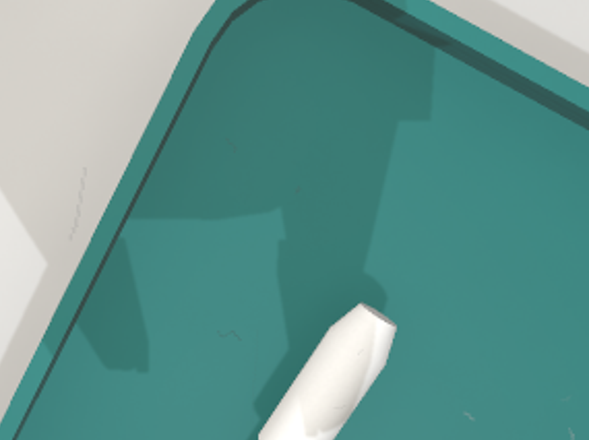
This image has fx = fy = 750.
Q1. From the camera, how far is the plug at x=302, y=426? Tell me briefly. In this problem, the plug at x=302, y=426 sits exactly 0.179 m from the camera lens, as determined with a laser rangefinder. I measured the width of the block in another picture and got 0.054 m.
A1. The camera is 0.179 m from the plug at x=302, y=426.

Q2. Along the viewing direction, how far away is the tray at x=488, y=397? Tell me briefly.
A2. The depth is 0.198 m.

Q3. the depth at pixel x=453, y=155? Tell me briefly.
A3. It's 0.188 m away.

